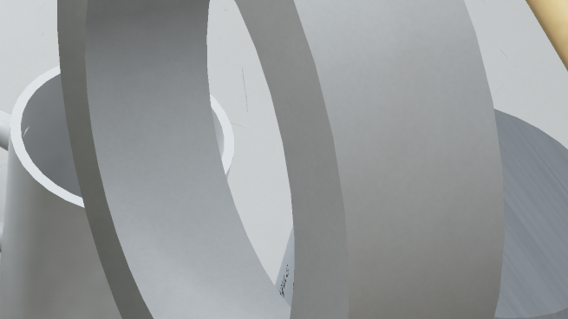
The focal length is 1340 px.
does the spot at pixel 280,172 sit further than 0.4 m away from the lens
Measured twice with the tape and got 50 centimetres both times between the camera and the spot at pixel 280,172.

yes

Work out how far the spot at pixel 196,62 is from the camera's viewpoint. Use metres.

0.244 m

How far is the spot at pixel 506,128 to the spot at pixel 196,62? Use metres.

0.109 m

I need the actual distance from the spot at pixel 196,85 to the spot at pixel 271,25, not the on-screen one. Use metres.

0.079 m

